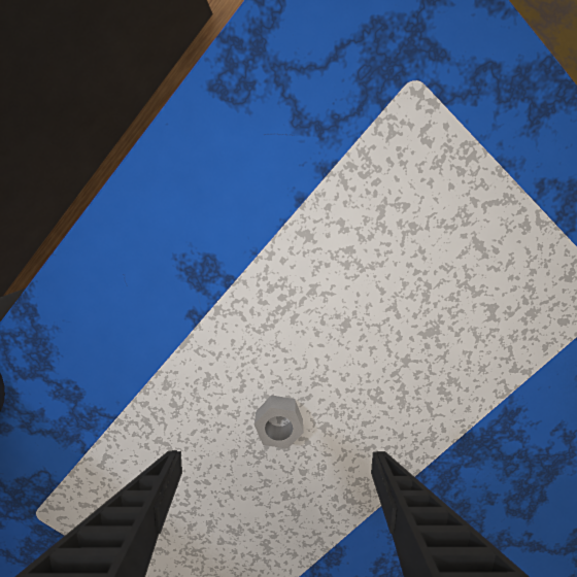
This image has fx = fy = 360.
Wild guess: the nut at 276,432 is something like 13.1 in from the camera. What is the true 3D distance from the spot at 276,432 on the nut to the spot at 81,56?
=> 27 in
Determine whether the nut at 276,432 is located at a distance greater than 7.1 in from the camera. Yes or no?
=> Yes
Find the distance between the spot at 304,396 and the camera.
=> 11 in
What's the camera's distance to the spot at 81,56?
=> 24 in
